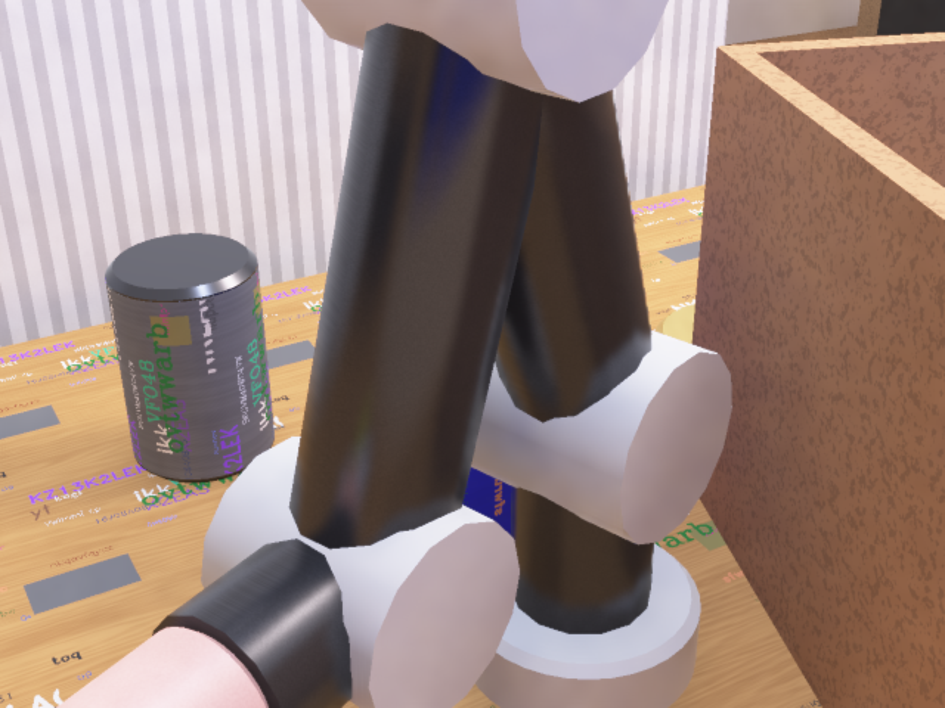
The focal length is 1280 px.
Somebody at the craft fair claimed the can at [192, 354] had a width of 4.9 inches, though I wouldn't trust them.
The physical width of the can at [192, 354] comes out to 2.8 inches.
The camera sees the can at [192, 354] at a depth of 24.1 inches.
